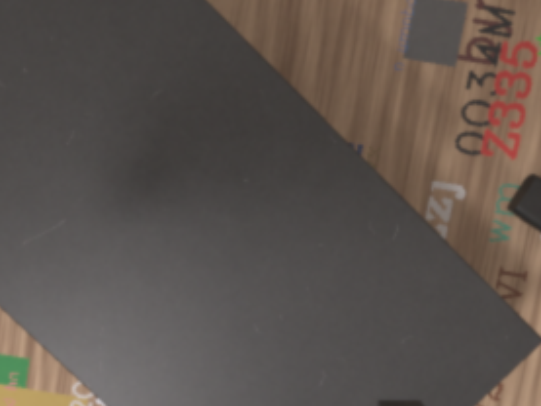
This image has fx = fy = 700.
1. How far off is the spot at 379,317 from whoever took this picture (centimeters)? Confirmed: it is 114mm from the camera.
11.4 centimeters.
